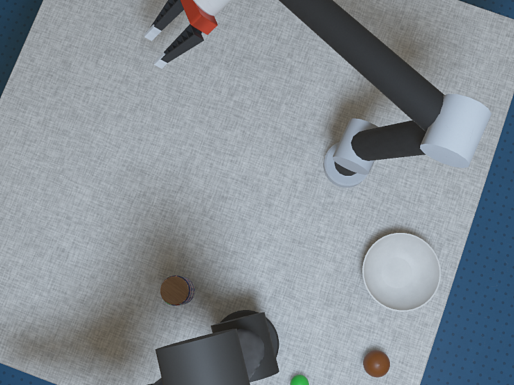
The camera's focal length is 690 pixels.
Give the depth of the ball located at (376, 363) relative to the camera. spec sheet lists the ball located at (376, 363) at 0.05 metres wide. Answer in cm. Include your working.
True span ≈ 5.0 cm (as stated)
Opposite edges: (363, 363), (389, 363)
Span in pixels = 389 − 363 = 26 px
Depth = focal length × true span ÷ span in pixels = 690 × 5.0 ÷ 26 = 132.7 cm
